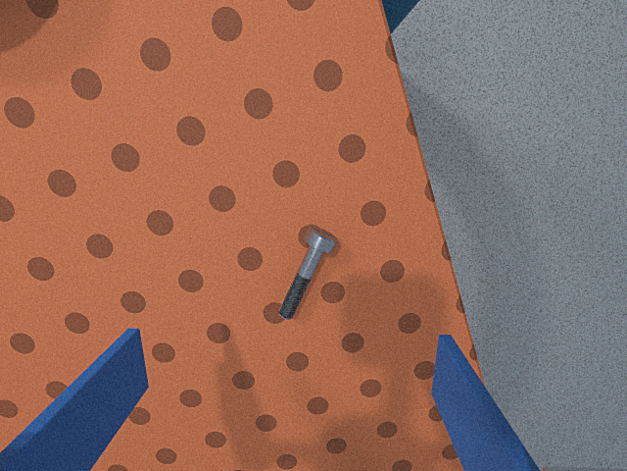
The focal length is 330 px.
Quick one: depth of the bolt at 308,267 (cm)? 15.3
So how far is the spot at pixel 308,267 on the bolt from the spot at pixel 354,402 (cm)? 9.4
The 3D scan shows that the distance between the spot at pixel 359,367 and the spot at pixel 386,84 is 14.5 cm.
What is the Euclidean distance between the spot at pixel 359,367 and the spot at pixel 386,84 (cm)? 14.5
